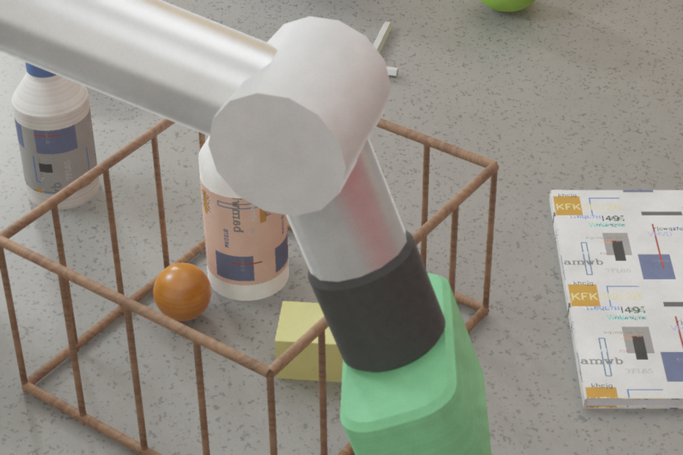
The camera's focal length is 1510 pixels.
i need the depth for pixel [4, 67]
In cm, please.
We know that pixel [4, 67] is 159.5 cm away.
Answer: 159.5 centimeters
